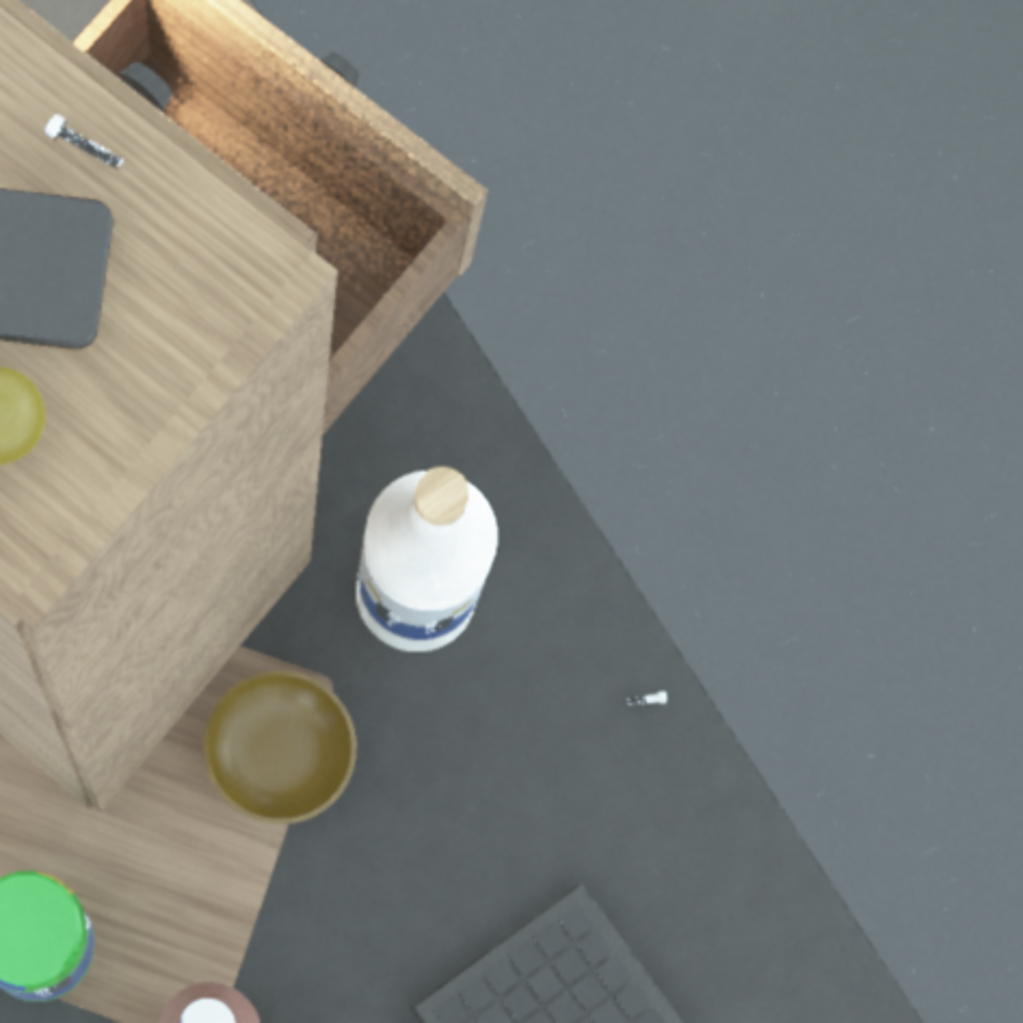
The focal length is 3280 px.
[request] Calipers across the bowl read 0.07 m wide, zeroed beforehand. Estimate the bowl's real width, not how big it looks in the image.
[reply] 0.07 m
